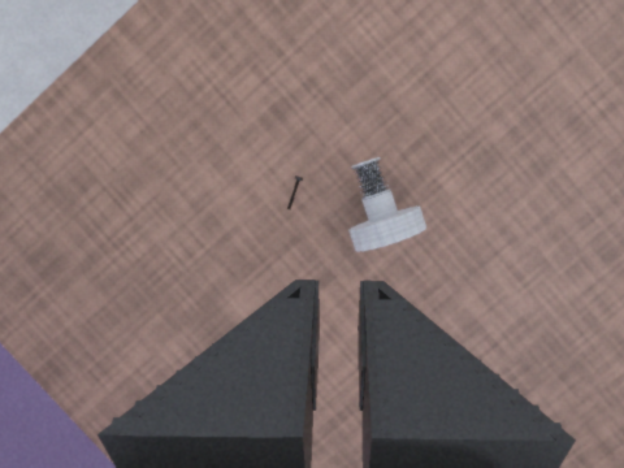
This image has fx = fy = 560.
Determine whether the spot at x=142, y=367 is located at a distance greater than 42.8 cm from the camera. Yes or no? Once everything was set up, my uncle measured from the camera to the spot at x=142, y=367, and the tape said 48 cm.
yes
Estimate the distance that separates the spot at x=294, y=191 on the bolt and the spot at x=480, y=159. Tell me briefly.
Straight line: 15 cm.
